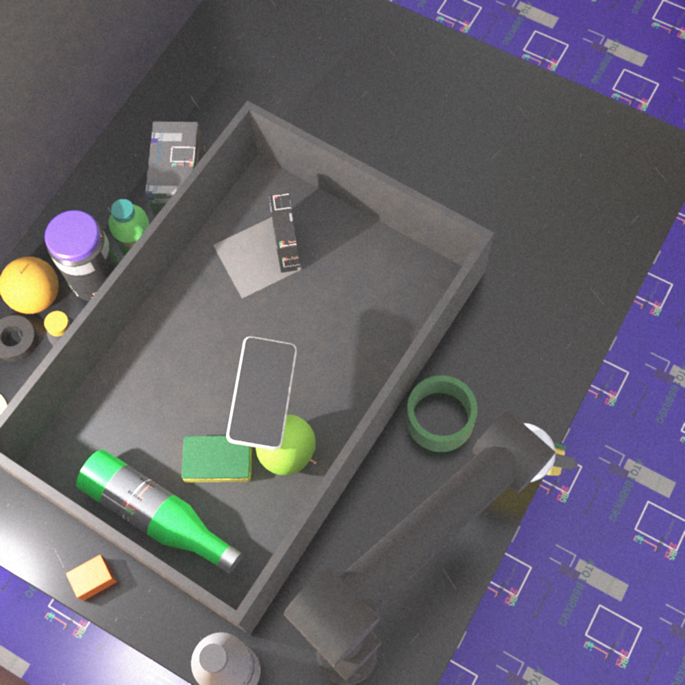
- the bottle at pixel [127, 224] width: 0.05 metres.
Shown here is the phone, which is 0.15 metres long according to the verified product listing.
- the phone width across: 0.07 metres.
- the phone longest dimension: 0.15 metres.
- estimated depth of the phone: 1.37 metres.
